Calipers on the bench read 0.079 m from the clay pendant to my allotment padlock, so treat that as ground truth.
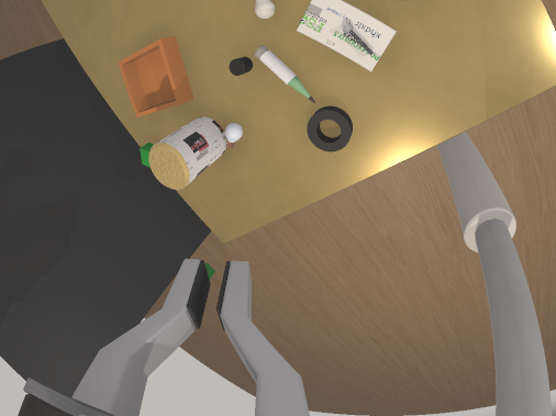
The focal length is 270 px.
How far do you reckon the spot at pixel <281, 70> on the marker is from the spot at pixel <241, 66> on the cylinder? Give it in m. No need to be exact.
About 0.05 m.

